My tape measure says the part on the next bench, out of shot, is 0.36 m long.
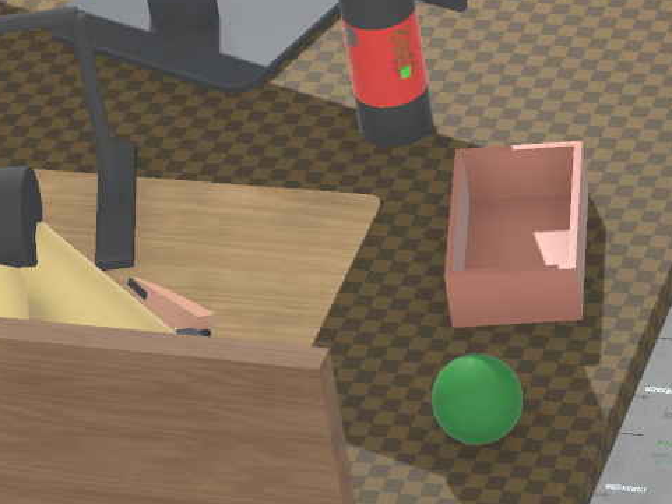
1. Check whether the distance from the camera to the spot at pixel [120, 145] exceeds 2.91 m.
Yes
